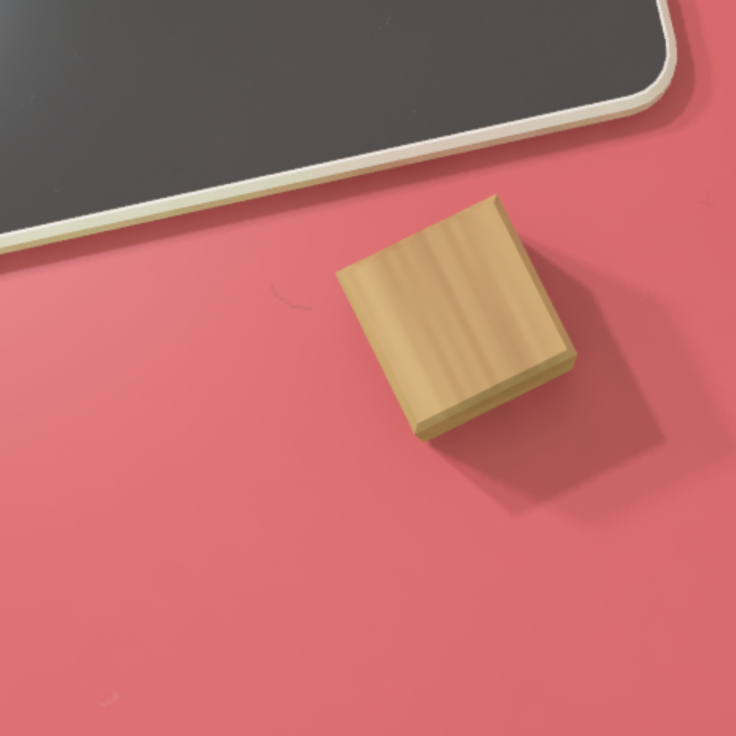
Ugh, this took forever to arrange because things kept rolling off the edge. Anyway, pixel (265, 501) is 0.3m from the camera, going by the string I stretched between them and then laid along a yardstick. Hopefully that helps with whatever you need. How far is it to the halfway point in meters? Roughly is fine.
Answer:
0.15
